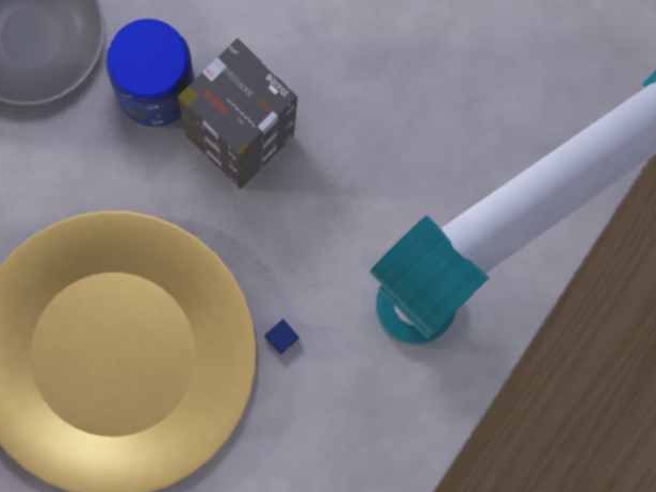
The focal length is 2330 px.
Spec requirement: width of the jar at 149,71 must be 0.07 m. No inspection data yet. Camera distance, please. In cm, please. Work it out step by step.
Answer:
Physical span ≈ 7.1 cm
Edges: (111, 82), (190, 62)
Span in pixels = √((190 − 111)² + (82 − 62)²) = 81 px
Distance = focal length × physical span ÷ span in pixels = 2330 × 7.1 ÷ 81 = 204.2 cm
